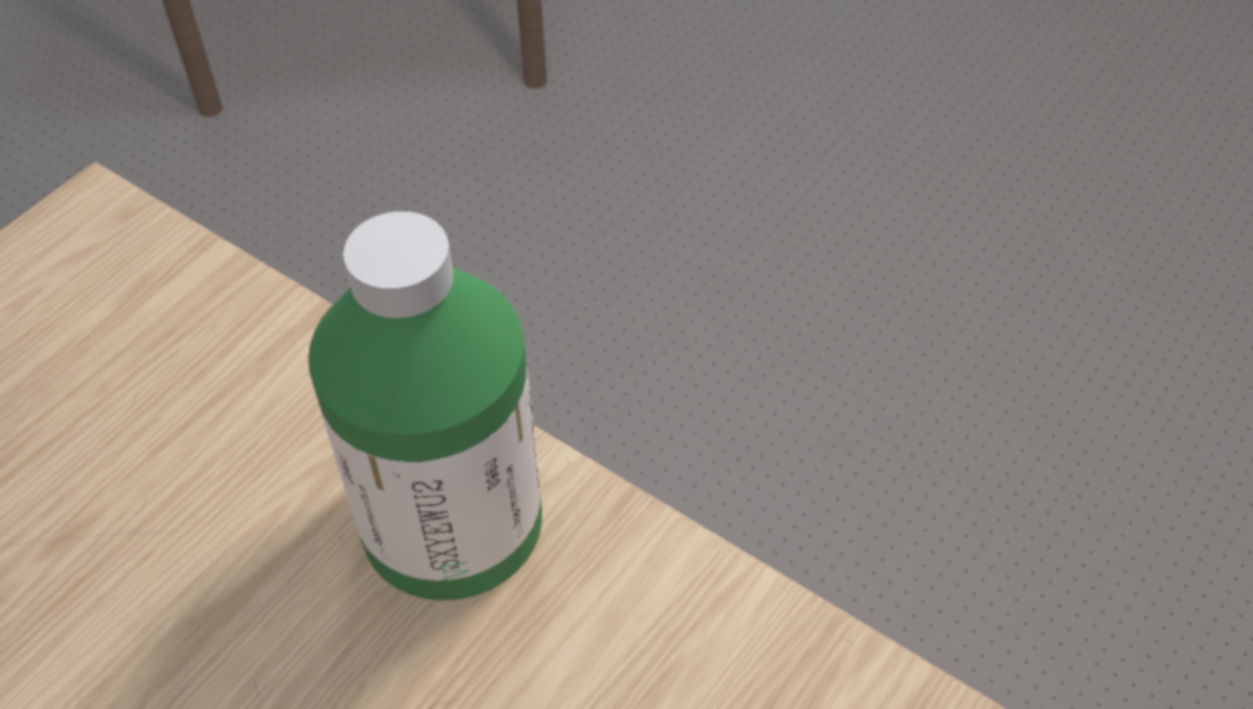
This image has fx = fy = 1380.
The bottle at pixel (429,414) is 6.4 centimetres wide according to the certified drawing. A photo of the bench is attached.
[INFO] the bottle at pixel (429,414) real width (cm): 6.4
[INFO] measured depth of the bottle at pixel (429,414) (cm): 41
